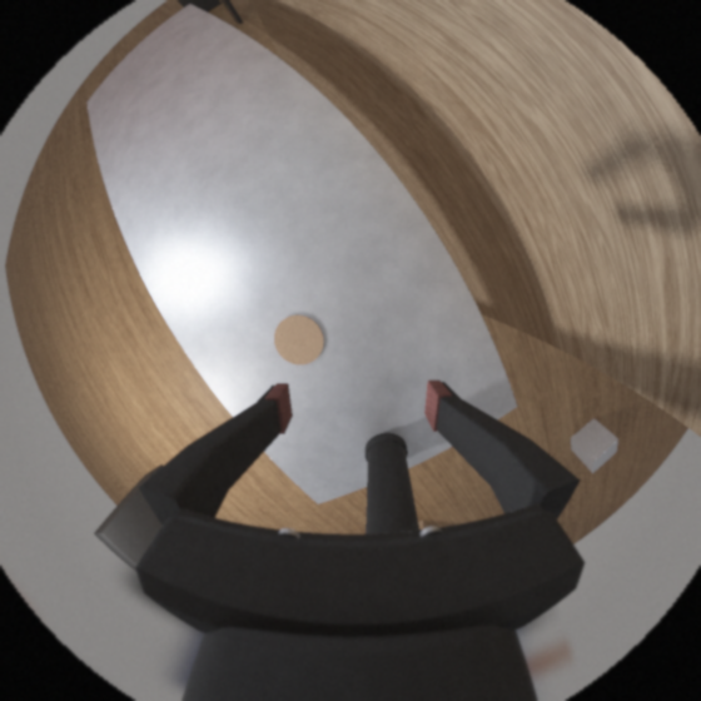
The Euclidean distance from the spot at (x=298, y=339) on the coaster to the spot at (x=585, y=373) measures 180.7 cm.
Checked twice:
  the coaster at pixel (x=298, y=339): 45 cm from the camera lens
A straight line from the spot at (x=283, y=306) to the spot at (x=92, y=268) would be 210.4 cm long.
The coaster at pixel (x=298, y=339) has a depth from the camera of 45 cm.
